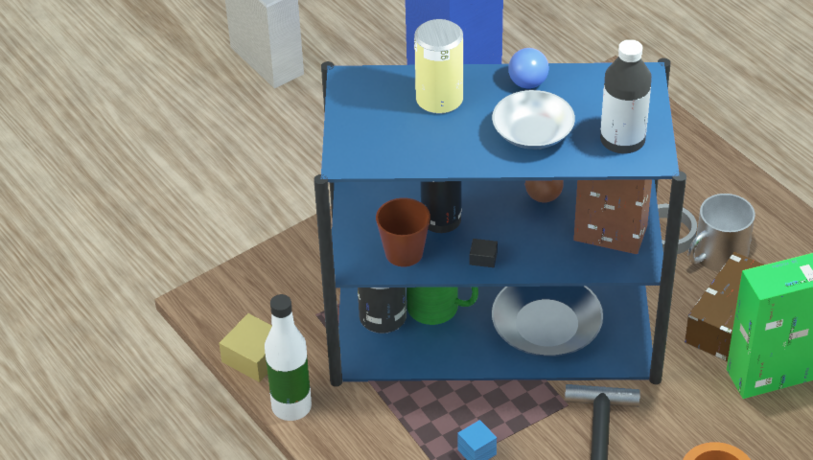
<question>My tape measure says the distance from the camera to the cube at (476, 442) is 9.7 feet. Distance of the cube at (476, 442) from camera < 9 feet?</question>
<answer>no</answer>
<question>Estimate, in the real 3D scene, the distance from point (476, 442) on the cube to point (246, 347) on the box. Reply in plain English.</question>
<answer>A straight line from point (476, 442) on the cube to point (246, 347) on the box would be 1.4 feet long.</answer>
